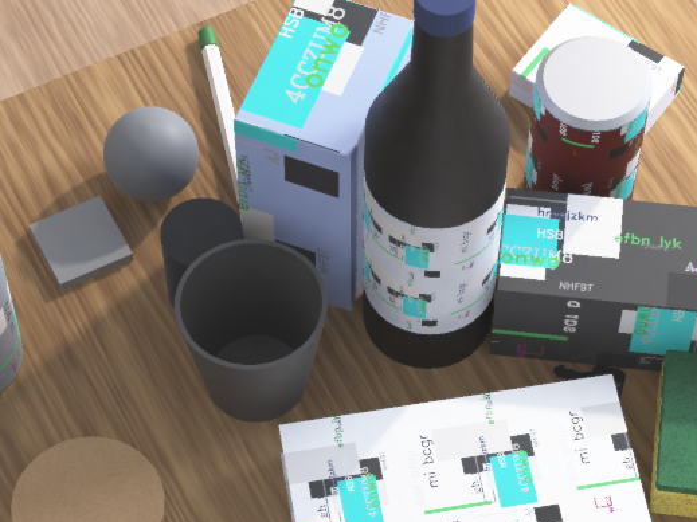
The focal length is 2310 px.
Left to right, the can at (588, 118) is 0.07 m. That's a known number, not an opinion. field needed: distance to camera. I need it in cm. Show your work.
Real span ~ 7.0 cm (as stated)
Edges: (531, 109), (645, 122)
Span in pixels = sqrt((645 - 531)**2 + (122 - 109)**2) = 115 px
Distance = focal length * real span / span in pixels = 2310 * 7.0 / 115 = 140.6 cm
